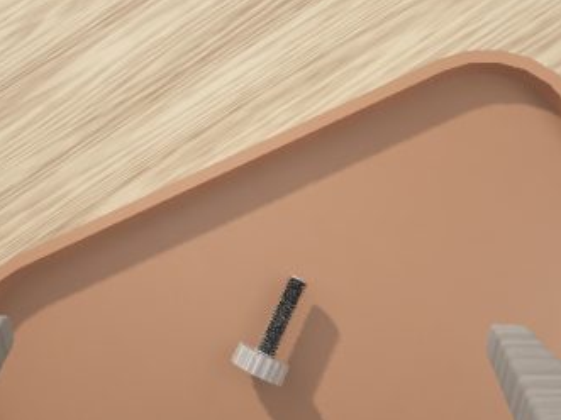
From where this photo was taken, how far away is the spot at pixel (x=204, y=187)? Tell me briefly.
24 cm.
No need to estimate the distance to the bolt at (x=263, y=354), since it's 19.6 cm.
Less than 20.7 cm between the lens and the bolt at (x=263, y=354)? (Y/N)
Y
